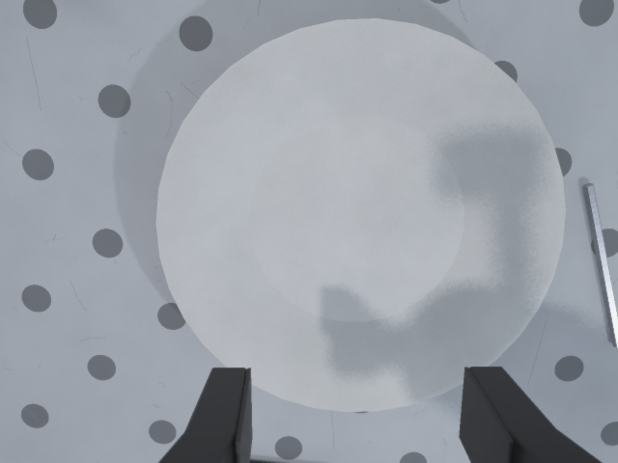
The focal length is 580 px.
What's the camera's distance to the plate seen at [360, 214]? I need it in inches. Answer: Close to 10 inches.
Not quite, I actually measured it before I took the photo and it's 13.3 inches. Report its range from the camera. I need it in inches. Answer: Using the given value, 13.3 inches.
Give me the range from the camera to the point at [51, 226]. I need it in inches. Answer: 13.6 inches.
